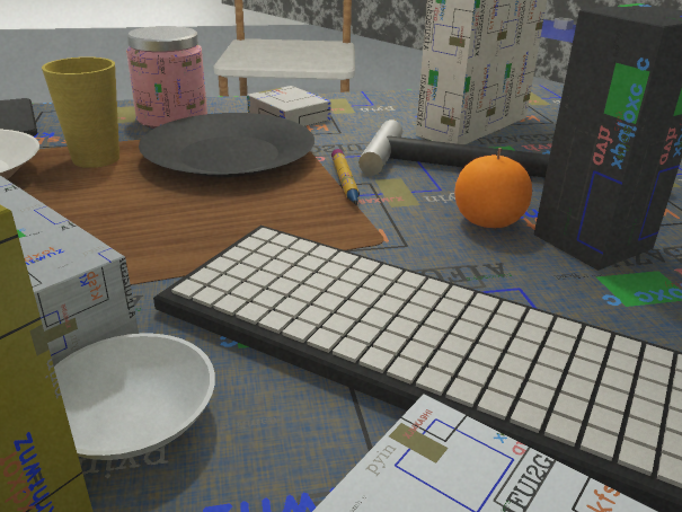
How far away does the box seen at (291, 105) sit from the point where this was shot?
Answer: About 801 mm.
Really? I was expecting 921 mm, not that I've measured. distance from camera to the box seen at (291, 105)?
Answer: About 801 mm.
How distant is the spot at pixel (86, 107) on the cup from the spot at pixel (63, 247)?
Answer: About 296 mm.
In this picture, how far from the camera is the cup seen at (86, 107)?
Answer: About 643 mm.
